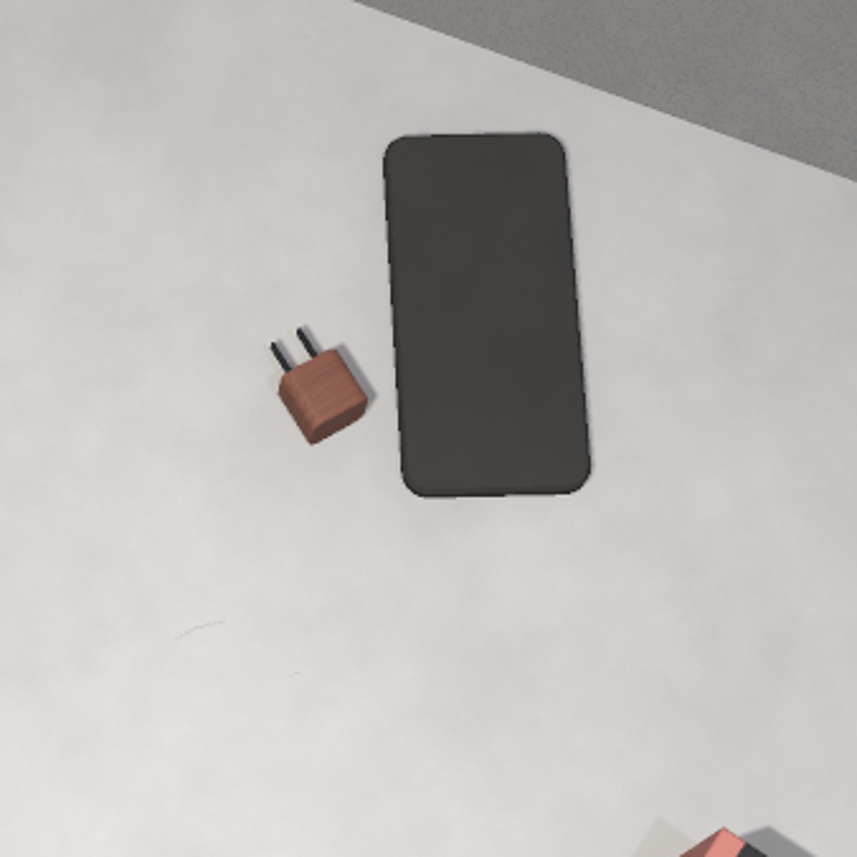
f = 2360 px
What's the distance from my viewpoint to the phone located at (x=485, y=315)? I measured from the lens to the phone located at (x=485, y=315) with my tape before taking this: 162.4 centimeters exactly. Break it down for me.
Distance from the camera = 162.4 cm (given)
Answer: 162.4 cm
